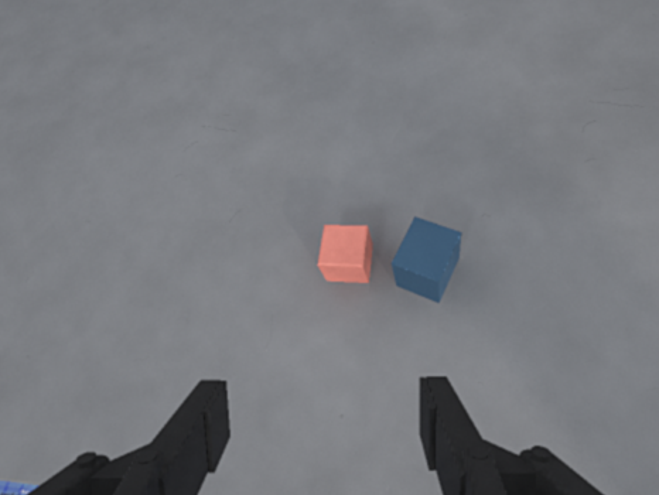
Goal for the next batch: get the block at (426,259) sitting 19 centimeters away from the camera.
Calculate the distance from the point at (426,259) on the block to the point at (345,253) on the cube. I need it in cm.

The distance is about 6.4 centimeters.

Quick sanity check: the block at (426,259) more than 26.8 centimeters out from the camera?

yes

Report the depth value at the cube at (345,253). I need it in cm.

It's 35.8 centimeters away.

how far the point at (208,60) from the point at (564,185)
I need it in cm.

roughly 42.5 centimeters

